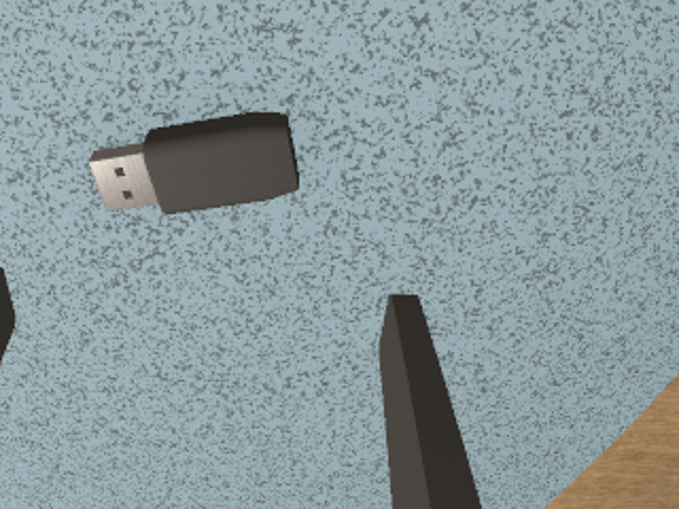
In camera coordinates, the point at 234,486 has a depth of 20.3 cm.
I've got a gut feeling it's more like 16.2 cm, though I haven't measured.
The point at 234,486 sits 20.3 cm from the camera.
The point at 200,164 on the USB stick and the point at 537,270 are 8.3 cm apart.
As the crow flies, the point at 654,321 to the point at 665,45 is 8.1 cm.
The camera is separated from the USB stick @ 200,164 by 11.6 cm.
